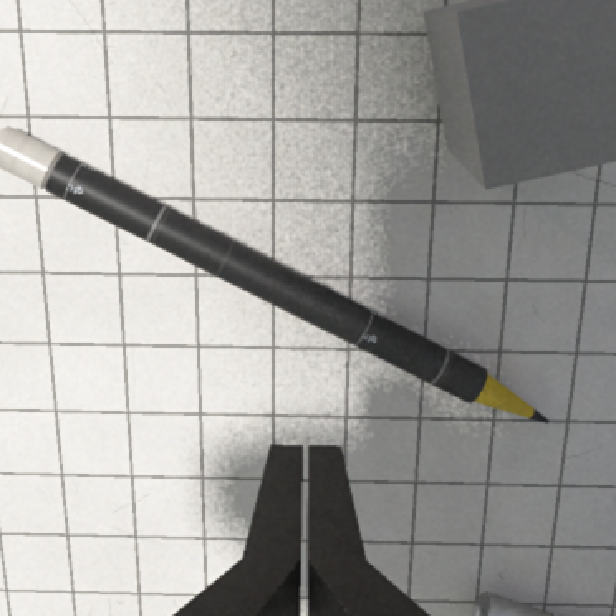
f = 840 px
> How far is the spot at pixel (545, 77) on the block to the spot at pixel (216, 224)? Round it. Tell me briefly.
Somewhere around 8 centimeters.
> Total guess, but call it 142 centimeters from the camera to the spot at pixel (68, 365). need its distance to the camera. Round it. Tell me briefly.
It's 19 centimeters away.
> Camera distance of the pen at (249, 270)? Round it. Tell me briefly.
17 centimeters.
